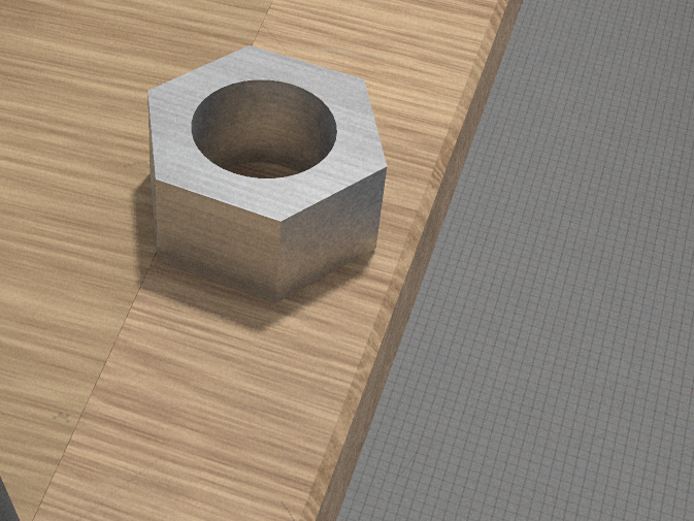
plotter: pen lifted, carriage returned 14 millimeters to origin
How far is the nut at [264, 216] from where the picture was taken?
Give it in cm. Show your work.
True size ≈ 3.9 cm
Edge pixels: (151, 177), (386, 170)
Apparent size = sqrt((386 - 151)^2 + (177 - 170)^2) = 235 px
Focal length ≈ 1380 px
Distance from the camera = focal length * true size / apparent size = 1380 * 3.9 / 235 = 22.9 cm
